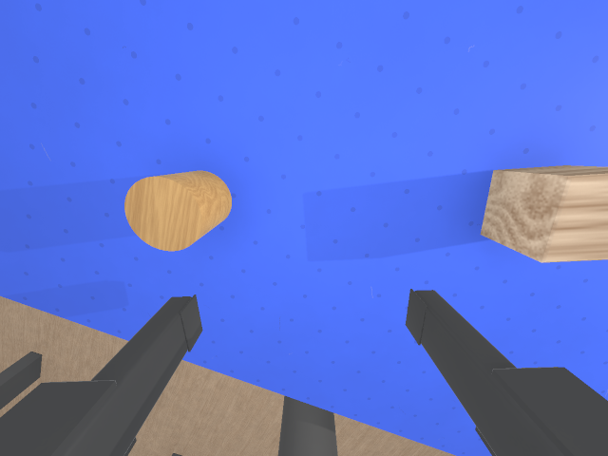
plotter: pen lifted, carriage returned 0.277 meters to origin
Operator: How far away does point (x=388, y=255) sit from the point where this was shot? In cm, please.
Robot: 18.1 cm
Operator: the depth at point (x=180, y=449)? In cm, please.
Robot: 181.1 cm
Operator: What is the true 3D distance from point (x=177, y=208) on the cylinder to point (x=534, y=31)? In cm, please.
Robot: 23.8 cm
